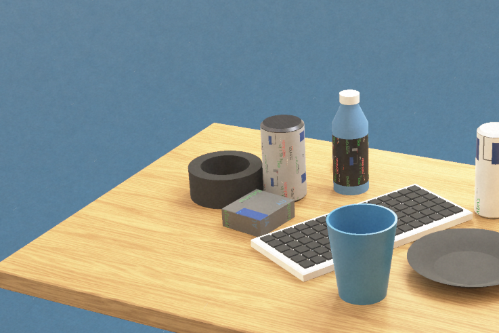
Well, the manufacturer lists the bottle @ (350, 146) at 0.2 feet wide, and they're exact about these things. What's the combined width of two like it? That would be 0.4 feet.
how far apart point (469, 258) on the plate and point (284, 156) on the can Straight line: 1.2 feet.
